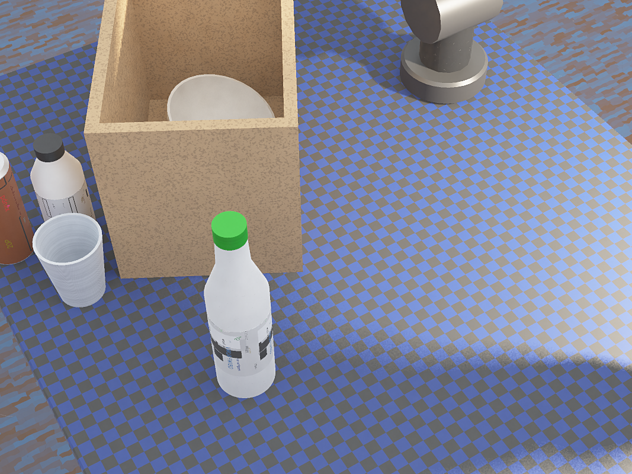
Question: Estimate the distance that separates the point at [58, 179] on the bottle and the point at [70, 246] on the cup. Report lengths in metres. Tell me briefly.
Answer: My estimate is 0.075 m.

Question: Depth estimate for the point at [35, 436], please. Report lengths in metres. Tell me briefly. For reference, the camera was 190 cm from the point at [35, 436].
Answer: 1.9 m, going by the figure you gave.

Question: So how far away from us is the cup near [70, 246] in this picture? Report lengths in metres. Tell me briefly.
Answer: The depth is 1.085 m.

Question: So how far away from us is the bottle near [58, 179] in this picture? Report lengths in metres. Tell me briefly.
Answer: 1.059 m from the camera.

